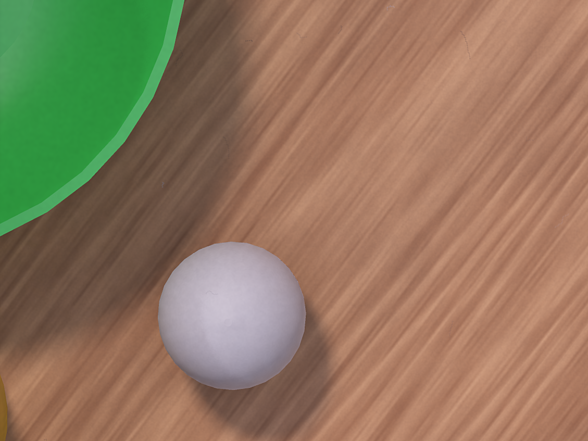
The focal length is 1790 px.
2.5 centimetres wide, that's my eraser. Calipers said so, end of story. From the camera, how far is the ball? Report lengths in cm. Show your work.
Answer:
Actual span ~ 4.2 cm
Endpoints: (171, 356), (293, 275)
Apparent span = sqrt((293 - 171)**2 + (356 - 275)**2) = 146 px
Depth = focal length * actual span / apparent span = 1790 * 4.2 / 146 = 51.5 cm
